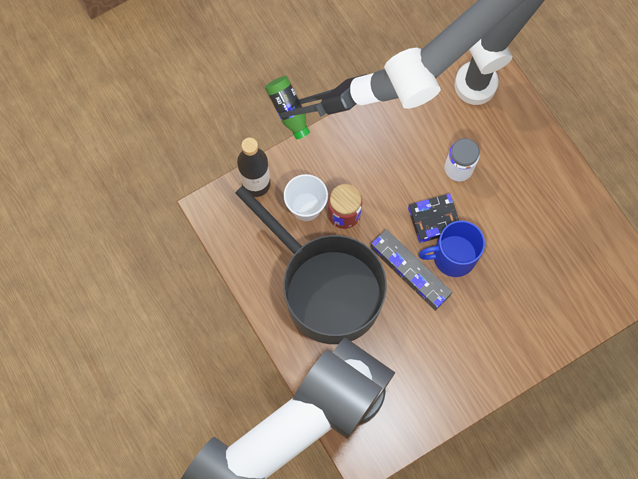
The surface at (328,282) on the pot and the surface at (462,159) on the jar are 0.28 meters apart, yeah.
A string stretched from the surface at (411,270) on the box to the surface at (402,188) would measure 0.14 meters.
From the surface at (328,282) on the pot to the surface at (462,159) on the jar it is 0.28 meters.
